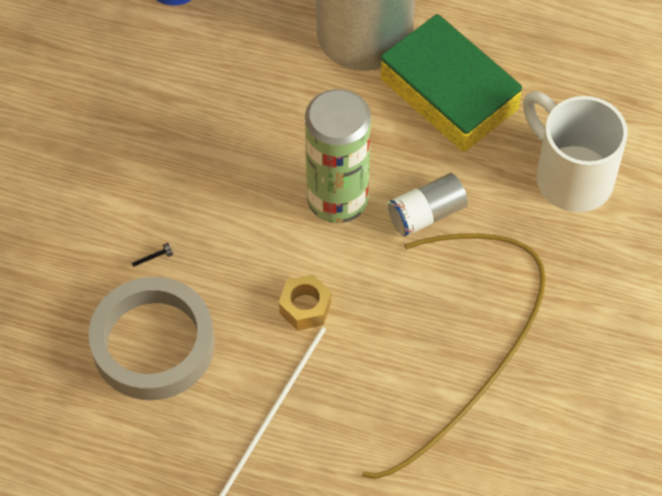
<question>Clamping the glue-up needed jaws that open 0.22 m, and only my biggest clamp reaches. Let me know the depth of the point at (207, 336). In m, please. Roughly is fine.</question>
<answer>1.4 m</answer>
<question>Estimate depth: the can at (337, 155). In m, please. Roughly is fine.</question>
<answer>1.4 m</answer>
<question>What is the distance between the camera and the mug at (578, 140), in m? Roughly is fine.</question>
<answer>1.5 m</answer>
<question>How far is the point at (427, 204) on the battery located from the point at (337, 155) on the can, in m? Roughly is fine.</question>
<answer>0.1 m</answer>
